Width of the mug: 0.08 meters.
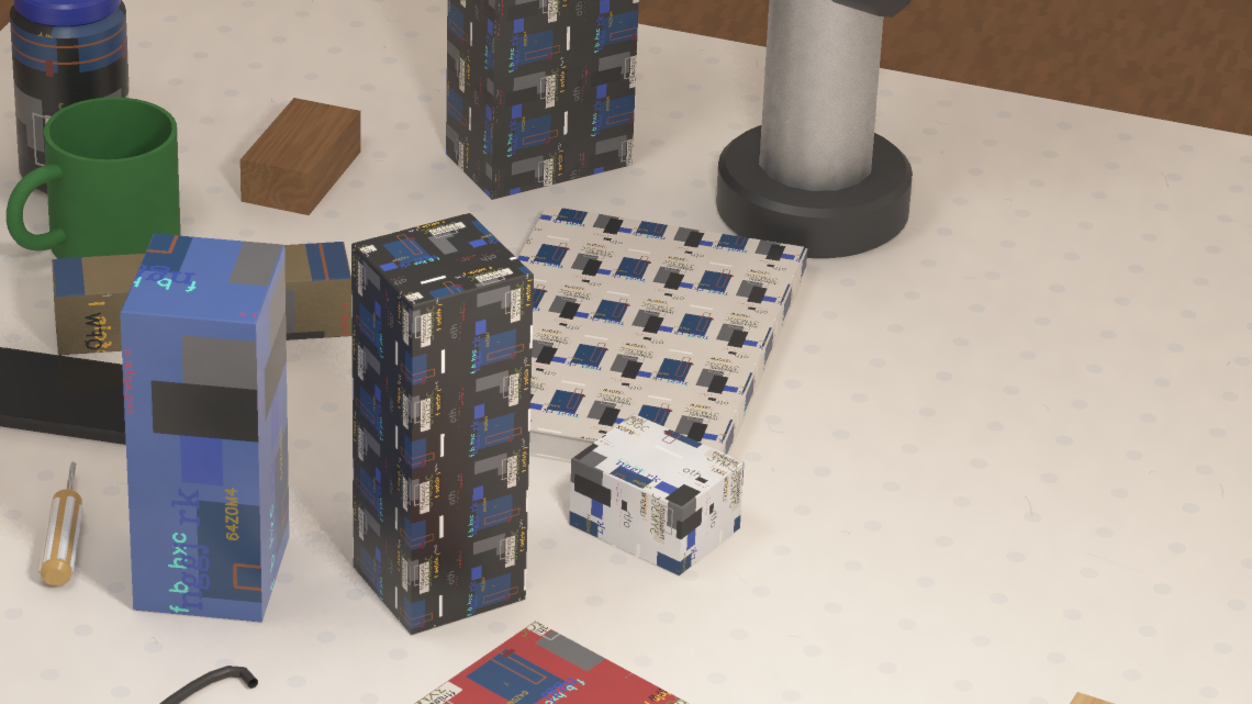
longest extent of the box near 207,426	0.17 meters
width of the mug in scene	0.08 meters
